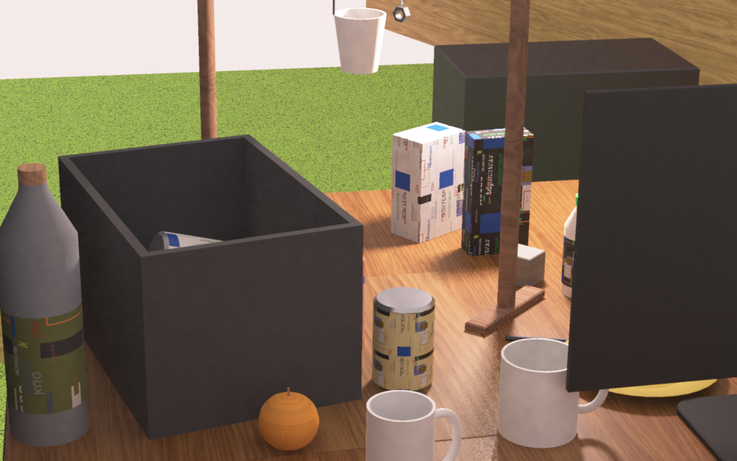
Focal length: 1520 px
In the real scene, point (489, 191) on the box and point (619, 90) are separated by 2.2 ft, point to point.
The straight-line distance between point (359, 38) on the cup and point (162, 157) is 1 ft.
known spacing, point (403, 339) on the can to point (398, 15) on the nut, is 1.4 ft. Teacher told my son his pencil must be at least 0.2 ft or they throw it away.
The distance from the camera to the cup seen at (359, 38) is 6.2 ft.
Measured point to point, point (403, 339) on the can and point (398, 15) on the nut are 1.4 ft apart.
